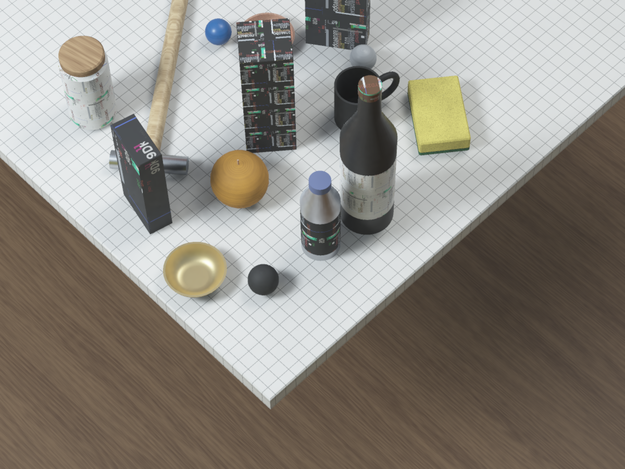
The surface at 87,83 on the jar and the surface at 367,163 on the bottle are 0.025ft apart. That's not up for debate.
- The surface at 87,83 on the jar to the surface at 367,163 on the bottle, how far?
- It looks closer to 1.4ft, so I'd double-check that 0.025ft.
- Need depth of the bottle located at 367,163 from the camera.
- 7.4ft
